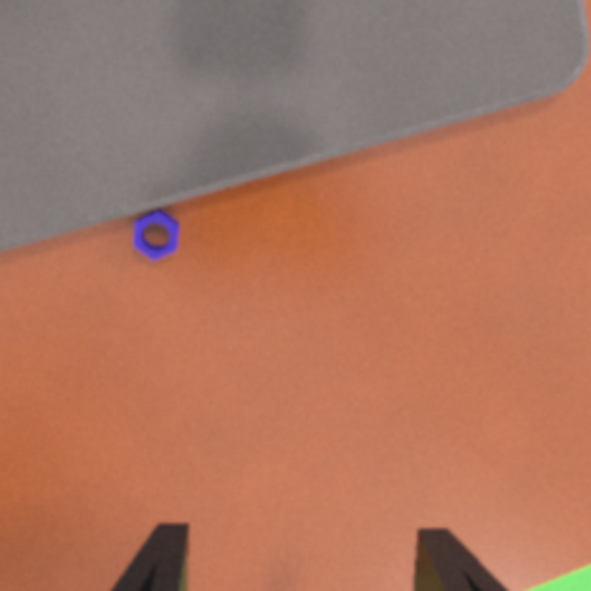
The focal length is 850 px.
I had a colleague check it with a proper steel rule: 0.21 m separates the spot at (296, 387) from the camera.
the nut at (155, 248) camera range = 0.194 m
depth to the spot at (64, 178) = 0.183 m
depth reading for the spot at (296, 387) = 0.21 m
